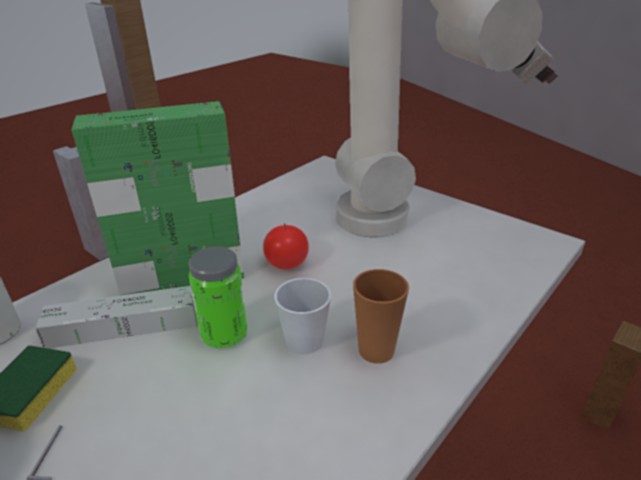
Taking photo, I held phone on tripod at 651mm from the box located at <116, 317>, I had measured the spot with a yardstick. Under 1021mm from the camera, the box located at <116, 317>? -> Yes.
